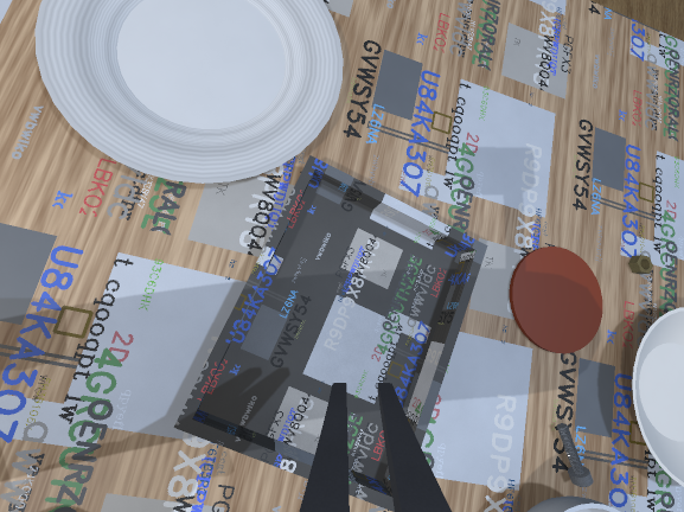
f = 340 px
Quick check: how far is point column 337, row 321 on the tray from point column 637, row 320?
approx. 28.4cm
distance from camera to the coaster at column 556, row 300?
approx. 30.1cm
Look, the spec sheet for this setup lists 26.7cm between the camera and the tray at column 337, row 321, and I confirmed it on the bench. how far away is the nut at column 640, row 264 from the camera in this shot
approx. 33.2cm
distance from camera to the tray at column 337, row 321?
26.7cm
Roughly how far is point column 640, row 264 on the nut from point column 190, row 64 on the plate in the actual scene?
approx. 44.2cm
